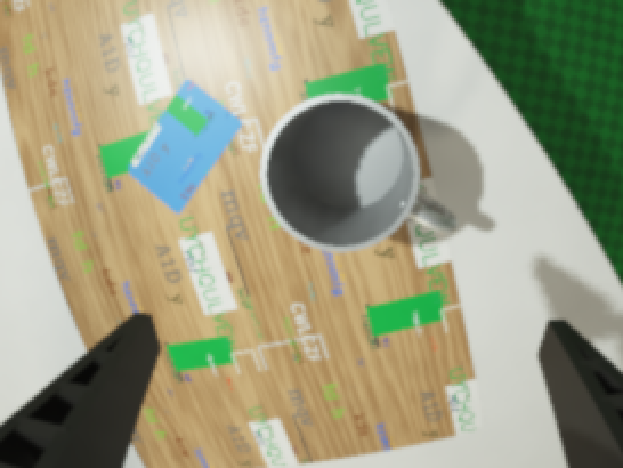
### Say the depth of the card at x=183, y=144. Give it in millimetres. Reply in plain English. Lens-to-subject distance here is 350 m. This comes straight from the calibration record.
It looks closer to 353 mm, so I'd double-check that 350 m.

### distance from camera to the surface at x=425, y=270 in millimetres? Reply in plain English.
Estimated at 357 mm.

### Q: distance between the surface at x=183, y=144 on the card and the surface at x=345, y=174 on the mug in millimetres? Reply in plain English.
It comes to 120 mm.

